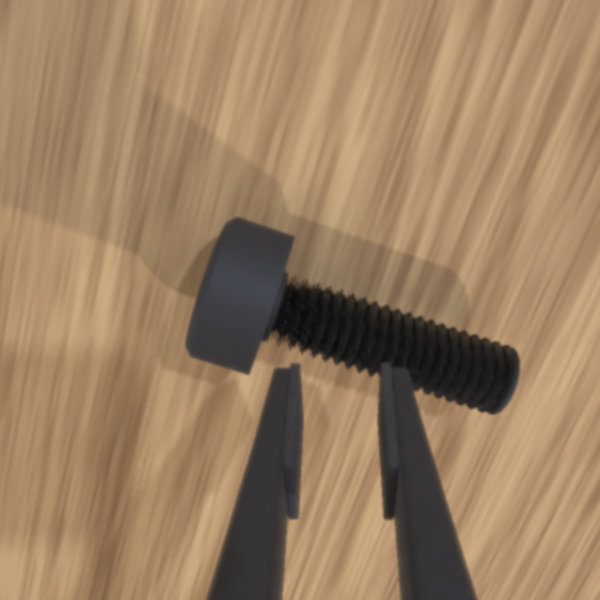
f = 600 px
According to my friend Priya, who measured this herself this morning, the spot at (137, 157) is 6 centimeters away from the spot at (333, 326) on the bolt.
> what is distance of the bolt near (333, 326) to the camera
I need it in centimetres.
13
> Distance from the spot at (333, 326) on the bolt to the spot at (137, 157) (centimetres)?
6
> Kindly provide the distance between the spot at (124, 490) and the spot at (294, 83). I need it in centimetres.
12
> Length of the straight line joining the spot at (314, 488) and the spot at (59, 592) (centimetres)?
8
